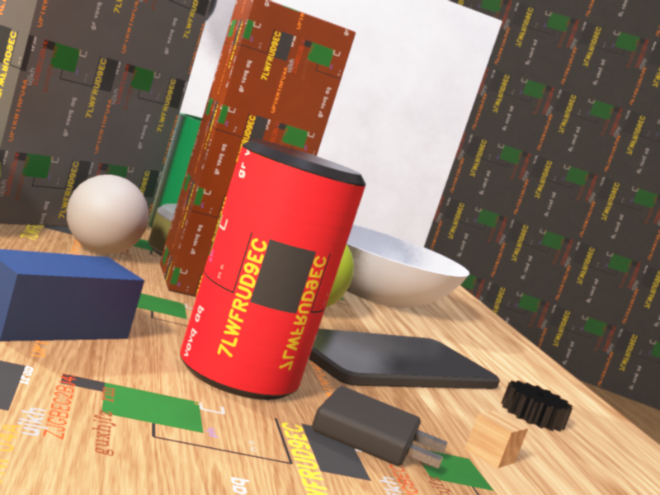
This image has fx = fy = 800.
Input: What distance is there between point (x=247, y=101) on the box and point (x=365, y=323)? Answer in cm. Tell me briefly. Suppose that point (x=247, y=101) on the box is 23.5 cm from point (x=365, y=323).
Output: It comes to 23.5 cm.
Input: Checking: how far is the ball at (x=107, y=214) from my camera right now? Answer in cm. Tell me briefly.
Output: 63.3 cm from the camera.
